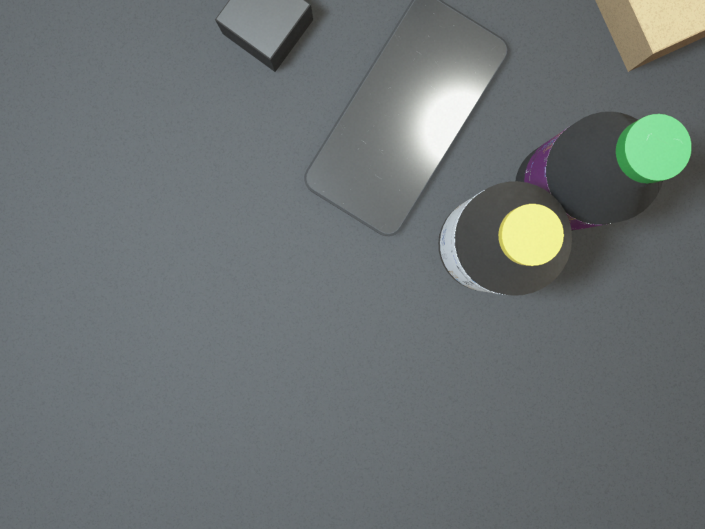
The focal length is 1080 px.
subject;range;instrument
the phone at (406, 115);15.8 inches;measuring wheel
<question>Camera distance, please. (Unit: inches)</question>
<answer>The depth is 15.8 inches.</answer>
